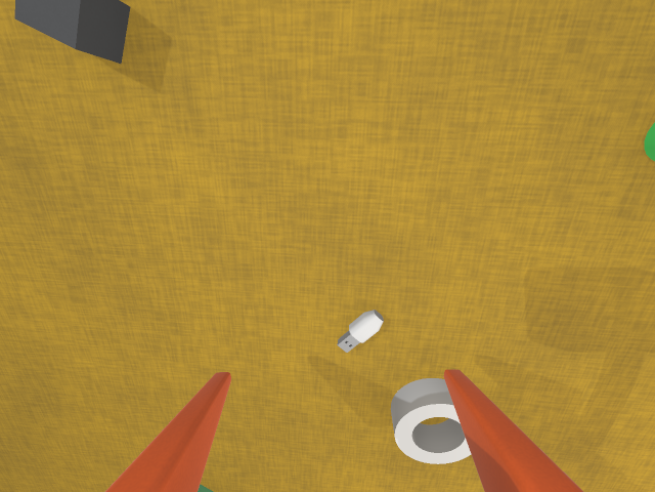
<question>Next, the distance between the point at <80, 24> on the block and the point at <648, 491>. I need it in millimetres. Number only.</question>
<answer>430</answer>
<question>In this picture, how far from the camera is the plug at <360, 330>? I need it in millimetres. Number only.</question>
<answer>162</answer>
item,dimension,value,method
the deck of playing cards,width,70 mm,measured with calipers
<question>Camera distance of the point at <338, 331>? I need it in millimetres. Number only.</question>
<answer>175</answer>
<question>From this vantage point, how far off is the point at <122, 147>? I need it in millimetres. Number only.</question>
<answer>145</answer>
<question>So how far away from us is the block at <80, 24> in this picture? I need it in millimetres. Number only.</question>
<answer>107</answer>
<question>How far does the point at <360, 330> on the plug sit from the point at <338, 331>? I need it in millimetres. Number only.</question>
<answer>19</answer>
